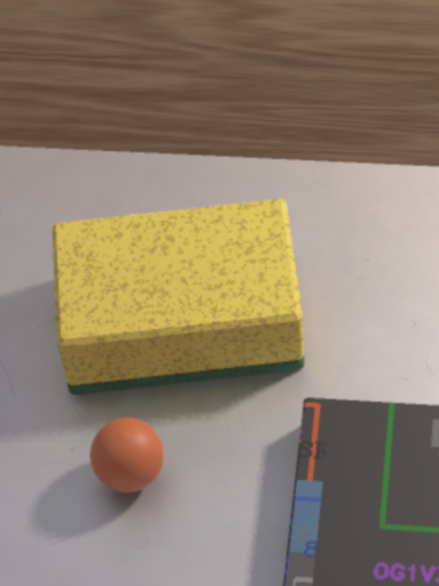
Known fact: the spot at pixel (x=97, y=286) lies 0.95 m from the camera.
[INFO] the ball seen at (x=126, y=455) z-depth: 0.905 m.
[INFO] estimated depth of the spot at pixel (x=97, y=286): 0.95 m.
